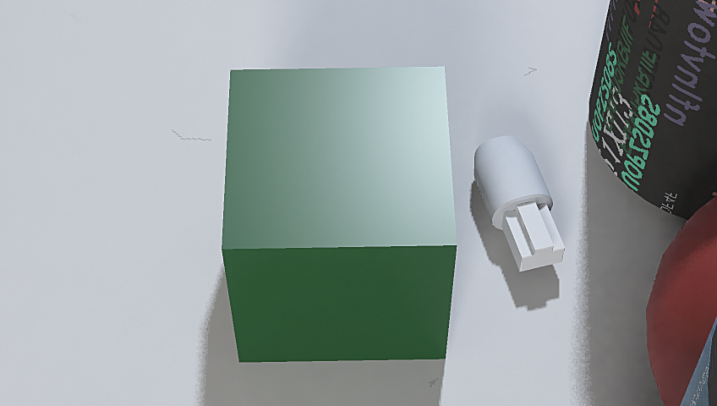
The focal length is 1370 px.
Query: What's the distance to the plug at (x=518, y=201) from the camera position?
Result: 35.6 cm
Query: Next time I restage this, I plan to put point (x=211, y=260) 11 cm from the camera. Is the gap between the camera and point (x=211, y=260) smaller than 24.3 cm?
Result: no
